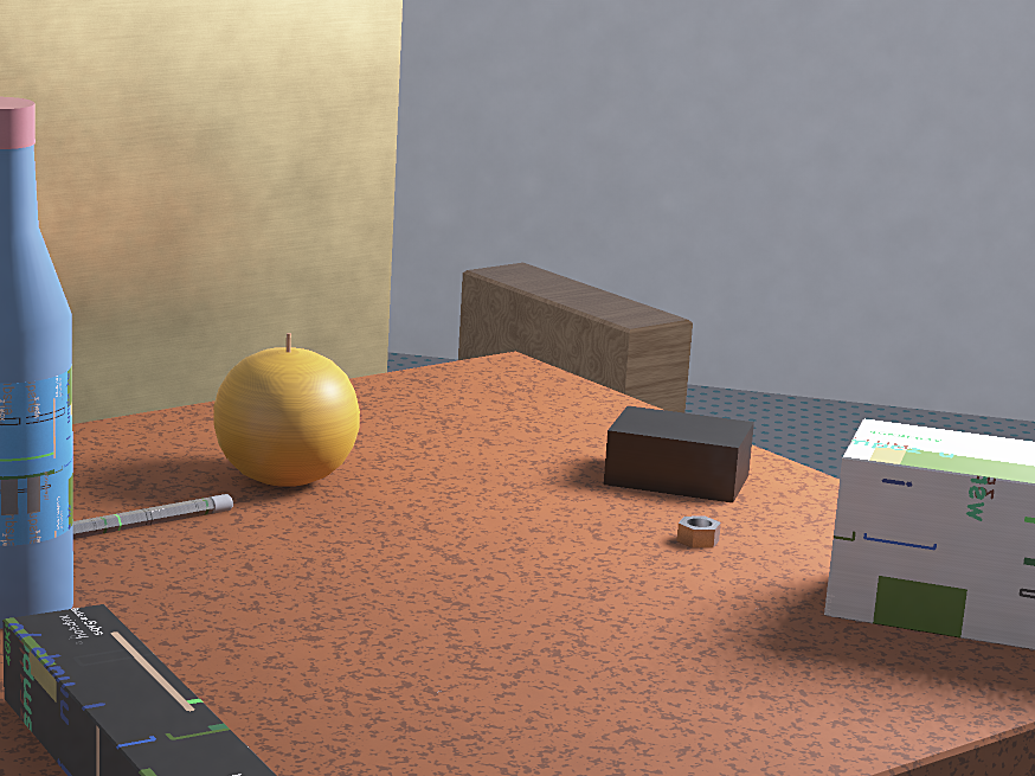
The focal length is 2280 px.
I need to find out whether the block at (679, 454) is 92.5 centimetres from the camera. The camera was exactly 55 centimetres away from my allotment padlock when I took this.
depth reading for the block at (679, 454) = 122.1 centimetres
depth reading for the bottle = 98.9 centimetres
